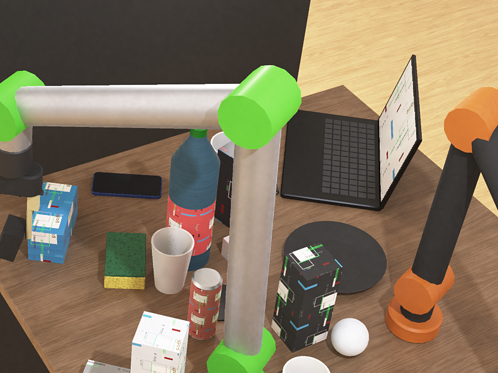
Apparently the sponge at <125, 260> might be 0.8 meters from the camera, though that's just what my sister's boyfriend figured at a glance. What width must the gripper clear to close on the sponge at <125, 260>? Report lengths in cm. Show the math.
Distance ≈ 190.1 cm
Edge pixels: (105, 260), (145, 261)
Size in pixels = √((145 − 105)² + (261 − 260)²) = 40 px
Focal length ≈ 1030 px
Real size = distance × size in pixels / focal length = 190.1 × 40 / 1030 = 7.4 cm
